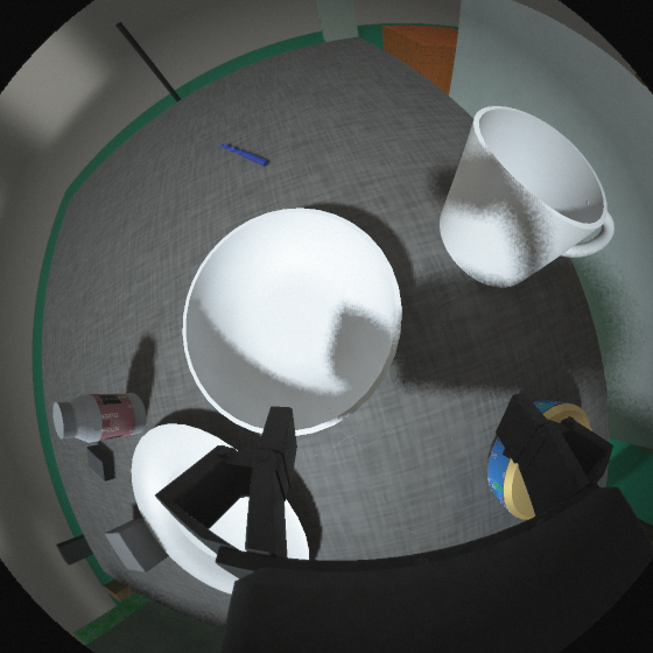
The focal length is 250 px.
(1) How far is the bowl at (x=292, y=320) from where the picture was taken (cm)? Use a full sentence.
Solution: The range from the camera to the bowl at (x=292, y=320) is 17.2 cm.
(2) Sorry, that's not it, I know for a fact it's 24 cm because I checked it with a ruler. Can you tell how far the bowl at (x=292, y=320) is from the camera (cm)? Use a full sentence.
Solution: The bowl at (x=292, y=320) has a depth from the camera of 24 cm.
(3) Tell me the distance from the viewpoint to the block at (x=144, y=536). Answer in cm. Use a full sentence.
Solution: The camera is separated from the block at (x=144, y=536) by 20.3 cm.
